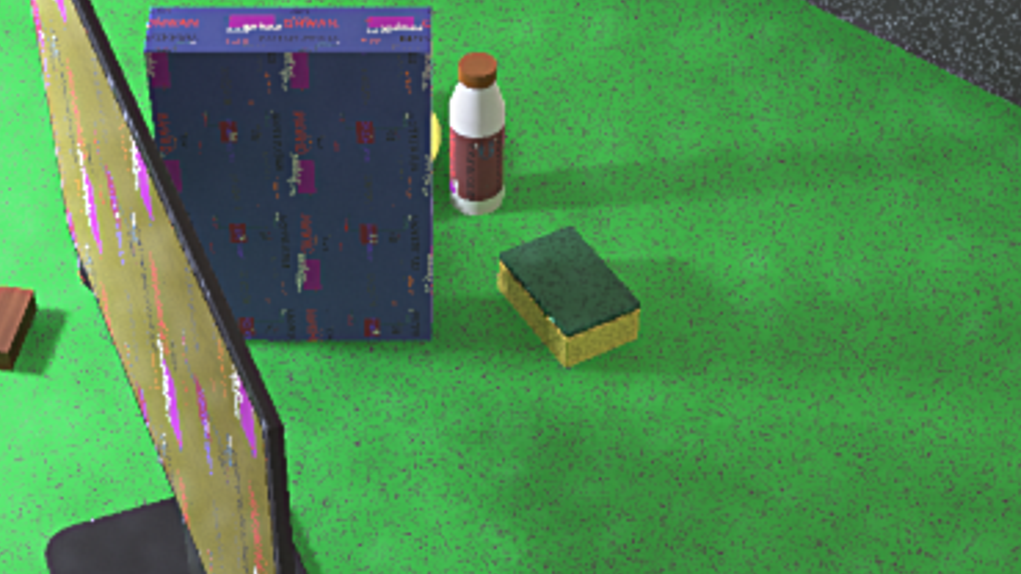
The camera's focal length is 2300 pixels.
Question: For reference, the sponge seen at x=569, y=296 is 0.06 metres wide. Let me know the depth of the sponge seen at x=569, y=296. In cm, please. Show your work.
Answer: Actual size = 6.0 cm, as given
Endpoints: (531, 327), (605, 265)
Size in the image = √((605 − 531)² + (327 − 265)²) = 97 px
Depth = focal length × actual size ÷ size in the image = 2300 × 6.0 ÷ 97 = 142.3 cm
